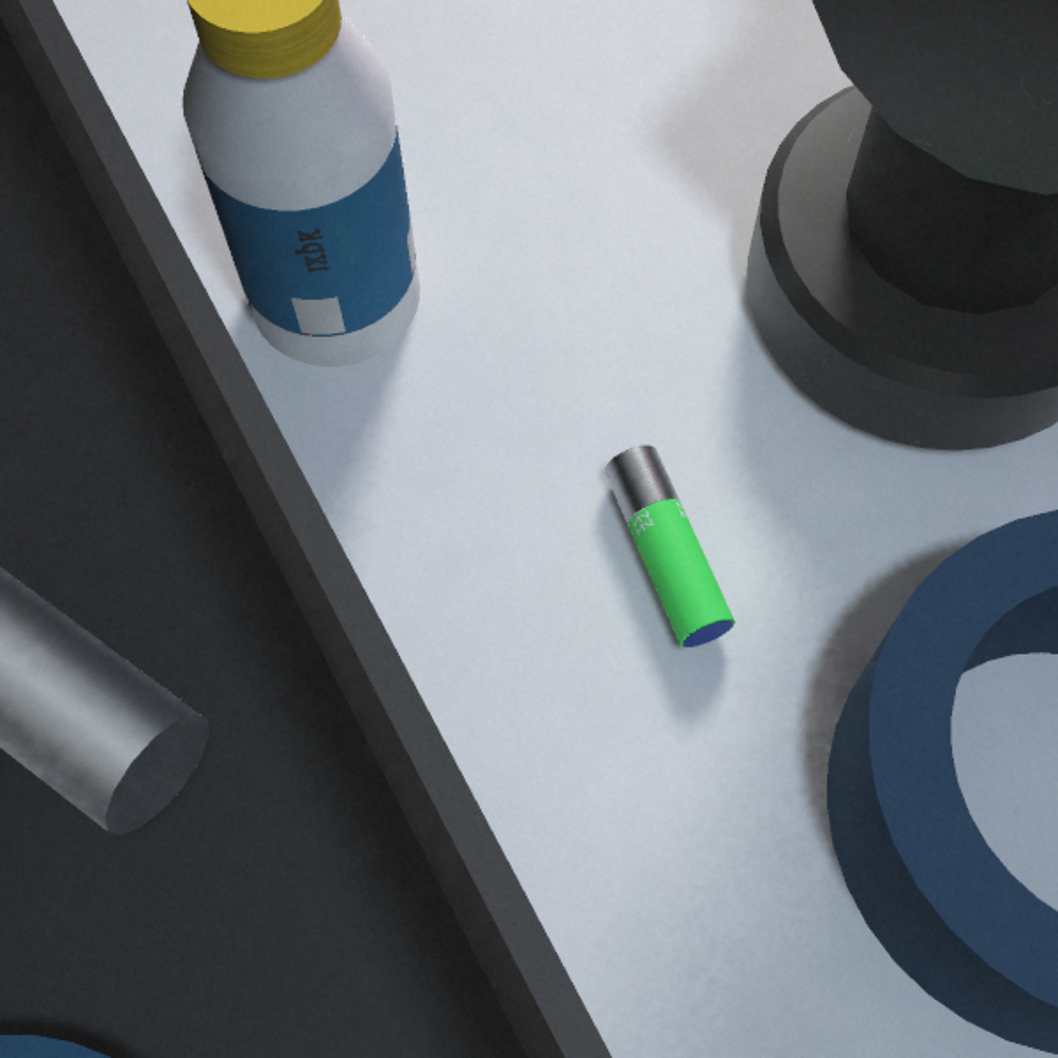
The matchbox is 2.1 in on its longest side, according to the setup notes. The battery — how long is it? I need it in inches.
Approximately 2 in.
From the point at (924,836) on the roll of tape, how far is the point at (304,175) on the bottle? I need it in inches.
My estimate is 7.4 in.
